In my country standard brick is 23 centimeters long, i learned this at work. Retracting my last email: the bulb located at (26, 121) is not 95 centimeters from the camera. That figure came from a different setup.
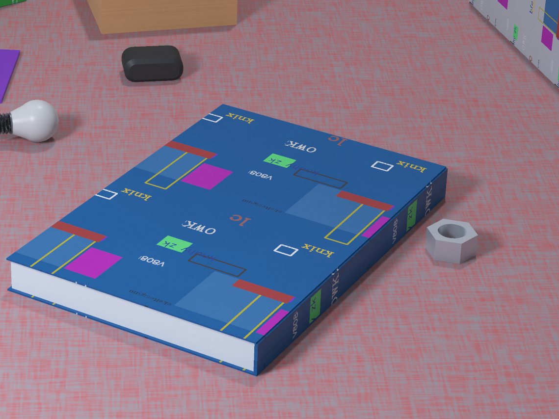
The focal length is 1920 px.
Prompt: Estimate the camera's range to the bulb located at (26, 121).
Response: 119.1 centimeters

